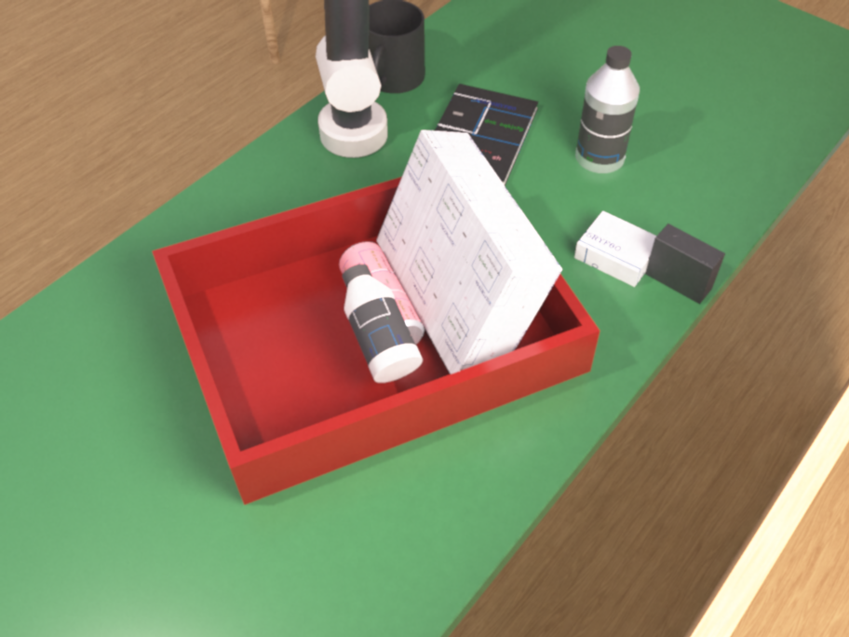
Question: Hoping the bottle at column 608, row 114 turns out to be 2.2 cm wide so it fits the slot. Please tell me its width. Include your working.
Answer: Depth ≈ 113.9 cm
Edge pixels: (583, 104), (634, 113)
Apparent span = √((634 − 583)² + (113 − 104)²) = 52 px
Focal length ≈ 900 px
Actual span = depth × apparent span ÷ focal length = 113.9 × 52 ÷ 900 = 6.6 cm
